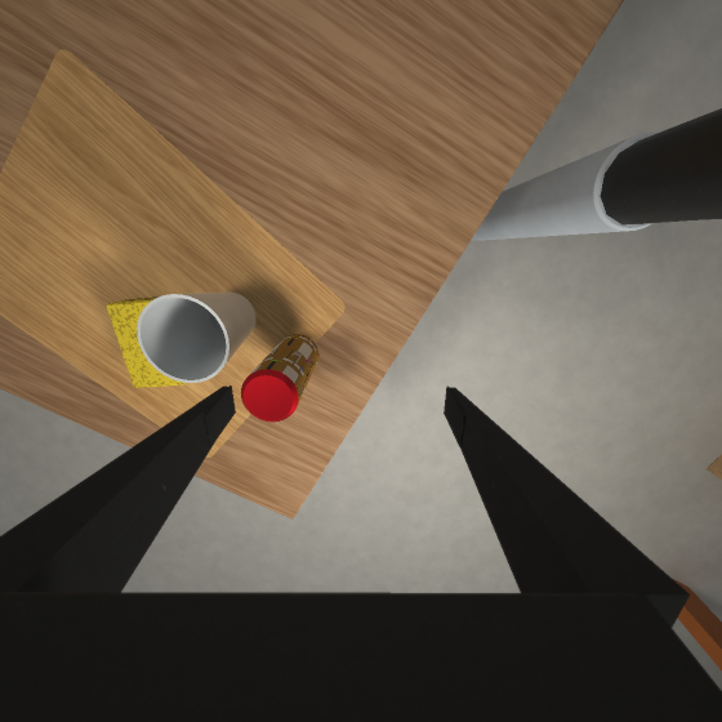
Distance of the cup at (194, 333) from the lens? 371 mm
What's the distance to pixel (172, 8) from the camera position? 310 mm
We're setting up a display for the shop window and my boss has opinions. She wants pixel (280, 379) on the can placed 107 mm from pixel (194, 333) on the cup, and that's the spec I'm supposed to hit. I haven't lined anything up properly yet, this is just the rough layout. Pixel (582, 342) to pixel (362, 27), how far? 1105 mm
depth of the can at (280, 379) 287 mm
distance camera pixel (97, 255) 386 mm
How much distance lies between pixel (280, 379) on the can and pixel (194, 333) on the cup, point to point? 154 mm
